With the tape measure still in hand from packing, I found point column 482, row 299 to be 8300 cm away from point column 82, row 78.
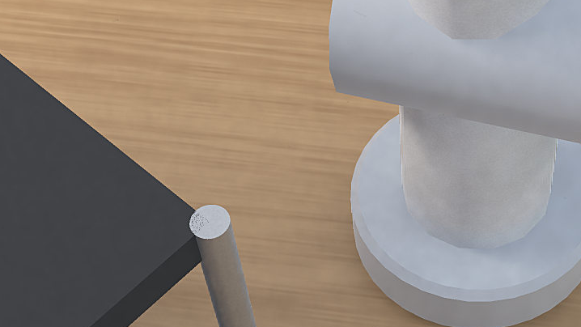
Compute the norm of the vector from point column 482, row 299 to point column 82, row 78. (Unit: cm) That 8300 cm doesn't fit this picture. I'd estimate 27.5 cm.
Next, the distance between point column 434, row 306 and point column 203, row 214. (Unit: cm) 27.1 cm
